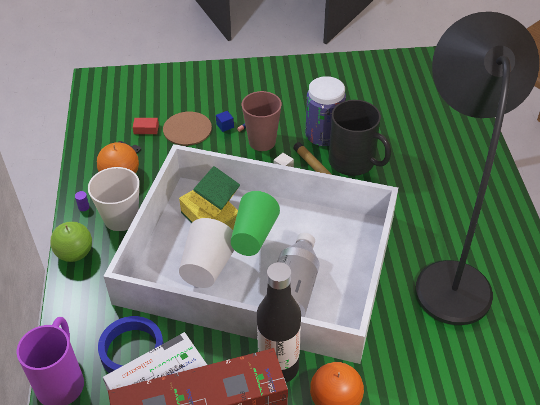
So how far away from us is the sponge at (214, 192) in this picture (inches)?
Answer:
about 49.4 in
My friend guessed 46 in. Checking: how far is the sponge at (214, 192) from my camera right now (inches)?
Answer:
about 49.4 in
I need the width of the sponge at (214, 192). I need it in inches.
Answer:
about 2.3 in
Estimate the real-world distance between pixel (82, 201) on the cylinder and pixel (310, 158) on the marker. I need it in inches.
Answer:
about 16.3 in
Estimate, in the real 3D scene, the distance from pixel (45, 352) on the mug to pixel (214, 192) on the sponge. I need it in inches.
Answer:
about 14.6 in
